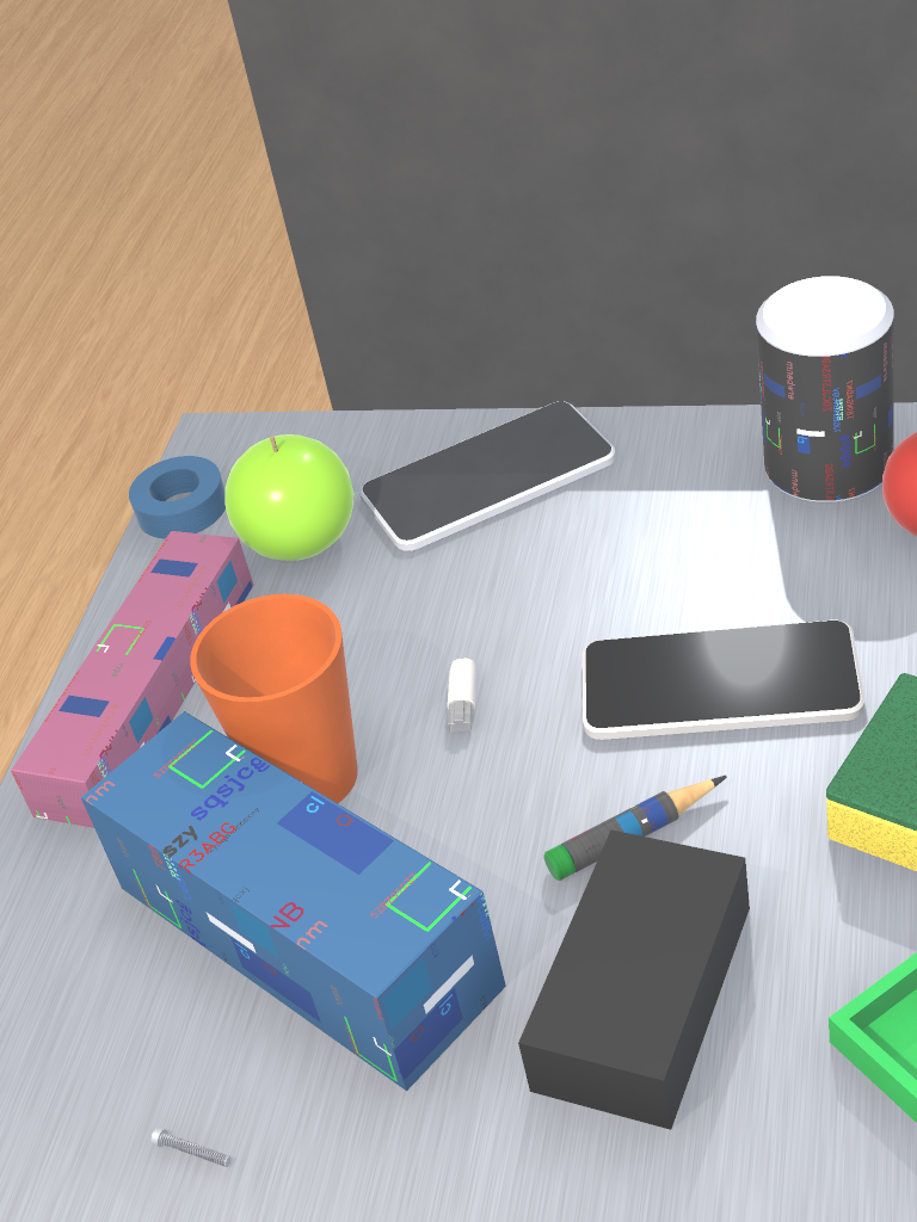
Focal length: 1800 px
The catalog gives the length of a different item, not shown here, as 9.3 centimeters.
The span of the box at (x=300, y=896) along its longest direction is 21 centimeters.
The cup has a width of 6.6 centimeters.
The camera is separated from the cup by 92.3 centimeters.
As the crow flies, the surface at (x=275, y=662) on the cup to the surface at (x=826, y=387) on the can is 33.2 centimeters.
